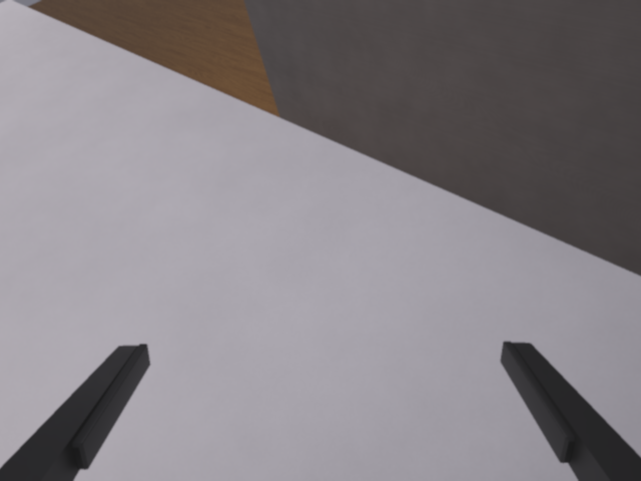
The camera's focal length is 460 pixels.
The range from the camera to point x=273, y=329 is 19 centimetres.
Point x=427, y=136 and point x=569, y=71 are 25 centimetres apart.
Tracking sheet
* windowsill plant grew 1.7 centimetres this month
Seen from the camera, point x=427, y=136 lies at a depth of 71 centimetres.
